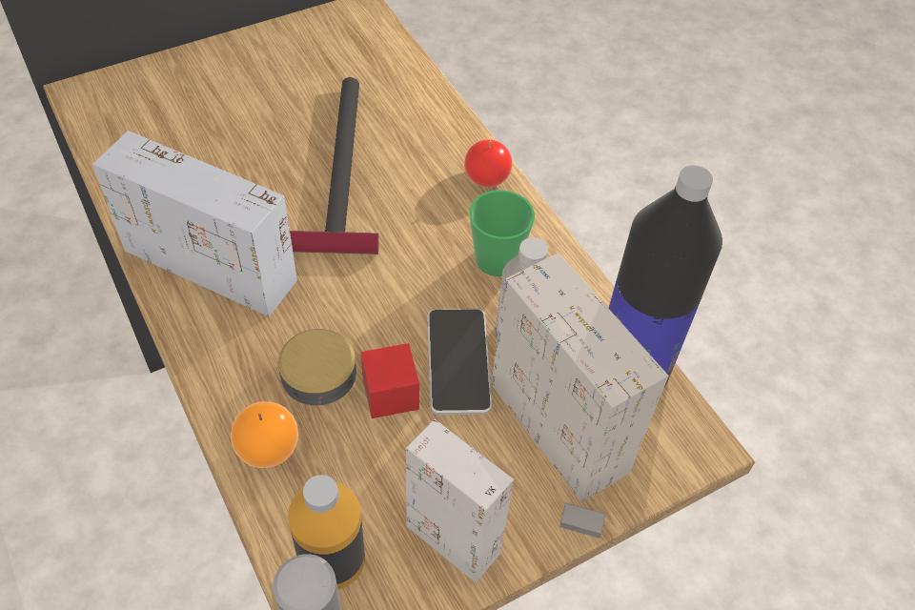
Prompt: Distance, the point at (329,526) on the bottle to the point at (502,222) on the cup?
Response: 19 inches.

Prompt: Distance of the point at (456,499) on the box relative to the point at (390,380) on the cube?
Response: 8.4 inches.

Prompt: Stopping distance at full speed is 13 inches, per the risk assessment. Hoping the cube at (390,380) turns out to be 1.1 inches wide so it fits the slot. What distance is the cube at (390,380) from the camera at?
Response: 40.1 inches.

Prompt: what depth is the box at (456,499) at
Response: 33.1 inches.

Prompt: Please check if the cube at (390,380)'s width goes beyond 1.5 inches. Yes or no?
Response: Yes.

